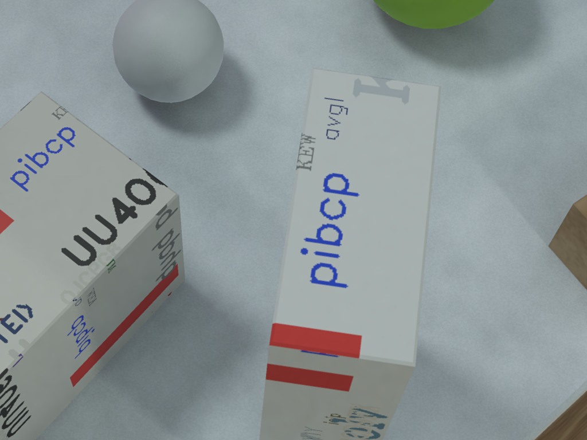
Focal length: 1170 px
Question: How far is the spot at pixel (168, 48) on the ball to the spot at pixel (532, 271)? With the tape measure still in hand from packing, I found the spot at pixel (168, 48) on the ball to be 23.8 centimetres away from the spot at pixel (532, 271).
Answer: Straight line: 23.8 centimetres.

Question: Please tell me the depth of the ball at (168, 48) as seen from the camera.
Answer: That's 64.2 centimetres.

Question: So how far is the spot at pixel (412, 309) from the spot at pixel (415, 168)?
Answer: I get 5.4 centimetres.

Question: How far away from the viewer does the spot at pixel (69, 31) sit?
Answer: It's 71.3 centimetres away.

